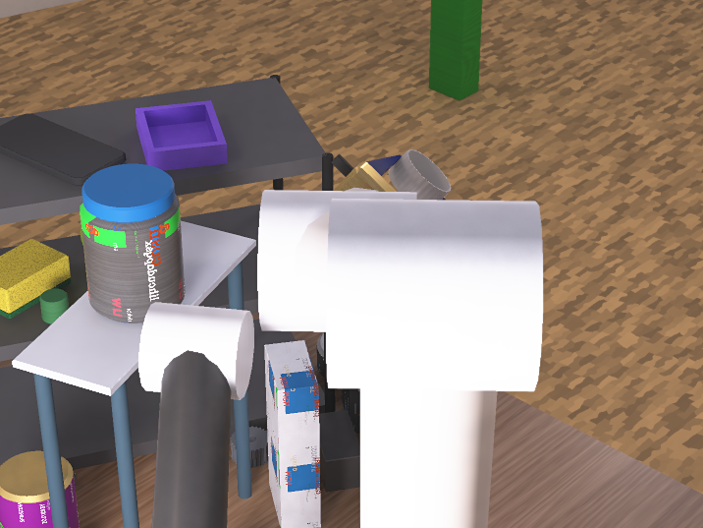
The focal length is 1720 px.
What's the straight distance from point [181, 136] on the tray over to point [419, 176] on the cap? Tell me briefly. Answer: It's about 11.8 in.
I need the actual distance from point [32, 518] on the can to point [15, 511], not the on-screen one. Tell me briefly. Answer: 0.7 in or so.
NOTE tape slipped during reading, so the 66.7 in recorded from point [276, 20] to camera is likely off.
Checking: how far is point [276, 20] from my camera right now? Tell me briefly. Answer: Its depth is about 172.3 in.
